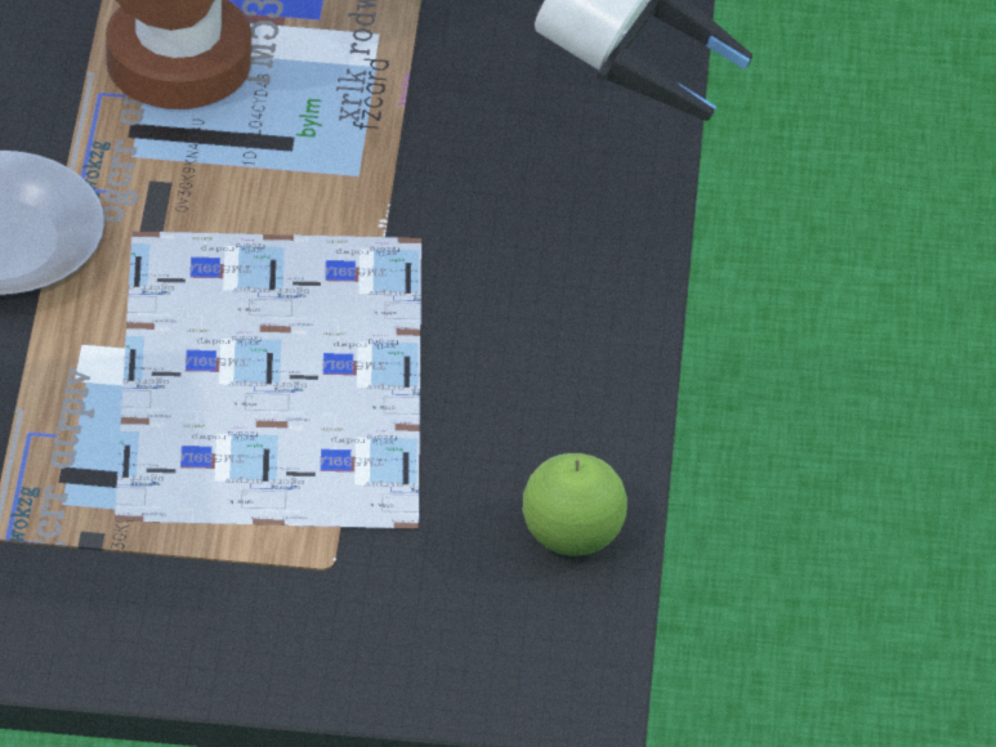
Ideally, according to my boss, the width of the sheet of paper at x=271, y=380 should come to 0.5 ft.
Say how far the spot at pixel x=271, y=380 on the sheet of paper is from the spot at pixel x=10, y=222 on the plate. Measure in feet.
0.8 ft
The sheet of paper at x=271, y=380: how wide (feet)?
0.7 ft
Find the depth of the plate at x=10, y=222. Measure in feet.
14.9 ft
